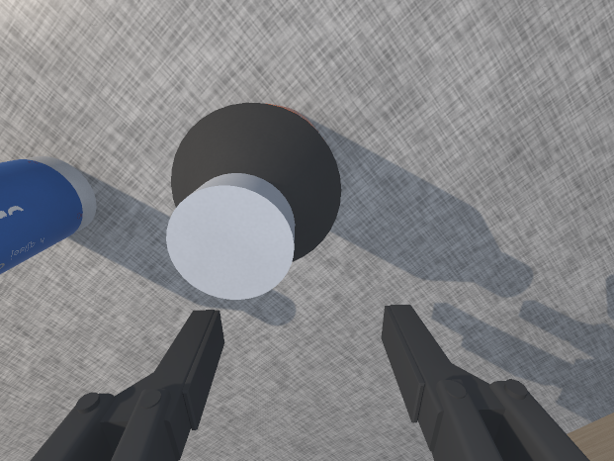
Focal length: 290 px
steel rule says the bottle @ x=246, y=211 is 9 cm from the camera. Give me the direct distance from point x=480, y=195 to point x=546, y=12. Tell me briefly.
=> Straight line: 16.2 cm.
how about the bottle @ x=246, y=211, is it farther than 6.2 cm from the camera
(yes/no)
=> Yes.
